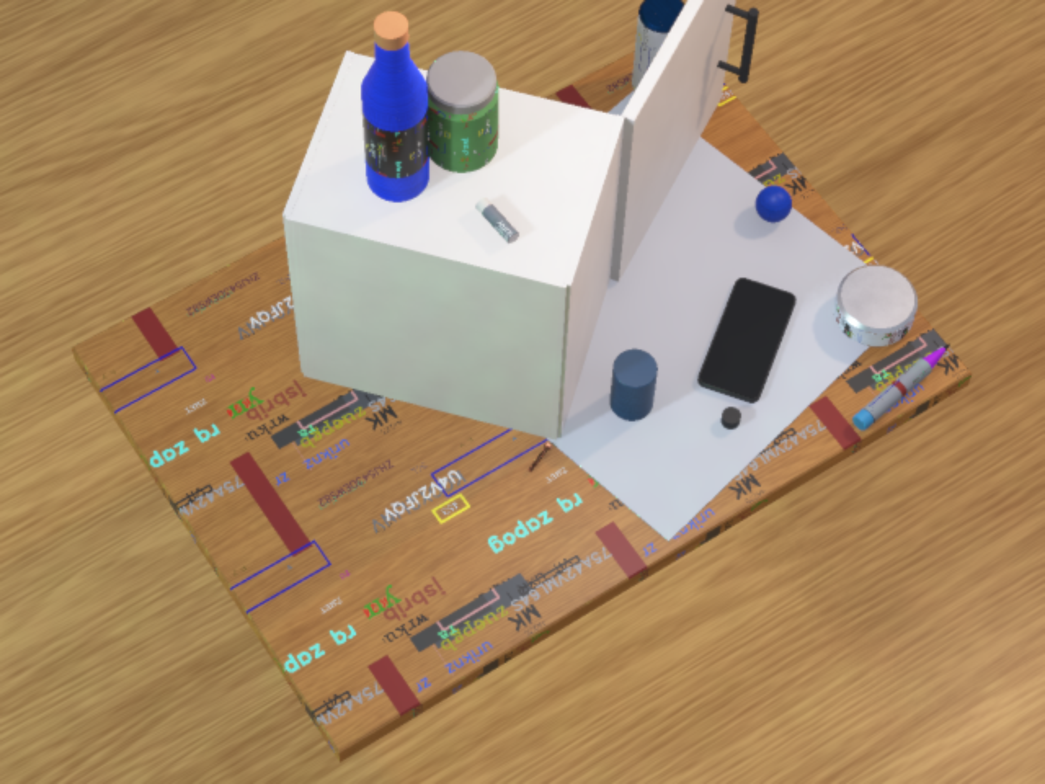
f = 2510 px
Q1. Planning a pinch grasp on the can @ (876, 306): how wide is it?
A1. 9 centimeters

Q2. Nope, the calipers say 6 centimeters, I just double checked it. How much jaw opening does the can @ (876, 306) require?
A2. 6 centimeters

